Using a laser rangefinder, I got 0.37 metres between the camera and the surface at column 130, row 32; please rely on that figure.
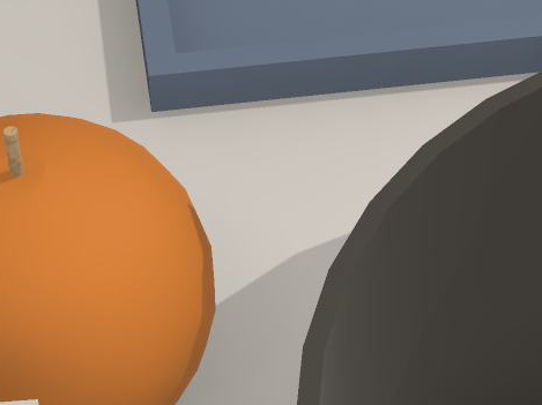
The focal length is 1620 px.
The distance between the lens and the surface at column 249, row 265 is 0.32 metres.
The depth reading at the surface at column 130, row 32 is 0.37 metres.
